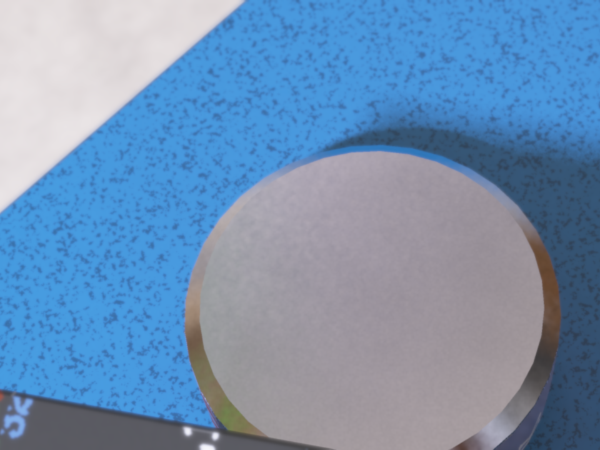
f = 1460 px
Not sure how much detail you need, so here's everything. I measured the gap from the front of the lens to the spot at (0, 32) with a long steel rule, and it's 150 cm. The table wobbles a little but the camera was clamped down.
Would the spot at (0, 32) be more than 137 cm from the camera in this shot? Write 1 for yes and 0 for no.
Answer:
1
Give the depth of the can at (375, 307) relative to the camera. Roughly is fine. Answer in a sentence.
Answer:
The can at (375, 307) is at a depth of 33 cm.
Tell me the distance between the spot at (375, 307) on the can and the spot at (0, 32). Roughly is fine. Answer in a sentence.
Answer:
As the crow flies, the spot at (375, 307) on the can to the spot at (0, 32) is 123 cm.
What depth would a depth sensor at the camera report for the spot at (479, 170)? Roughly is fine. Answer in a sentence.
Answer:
The distance from the camera to the spot at (479, 170) is 38 cm.
